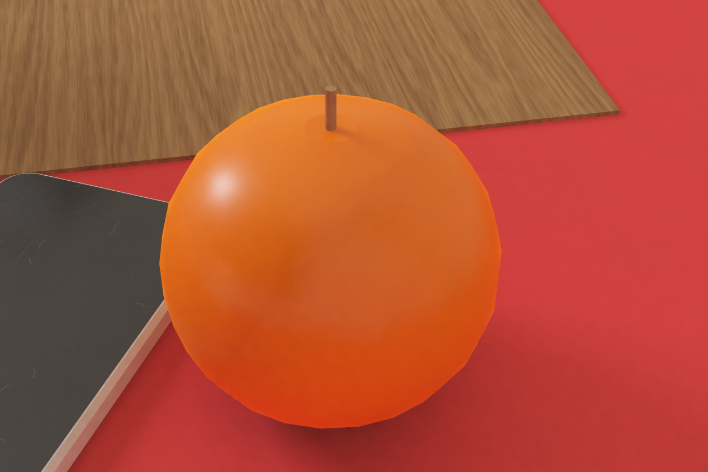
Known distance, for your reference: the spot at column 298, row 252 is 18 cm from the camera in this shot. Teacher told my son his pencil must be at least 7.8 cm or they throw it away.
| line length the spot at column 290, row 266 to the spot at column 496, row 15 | 20.3 cm |
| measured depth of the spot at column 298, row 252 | 18 cm |
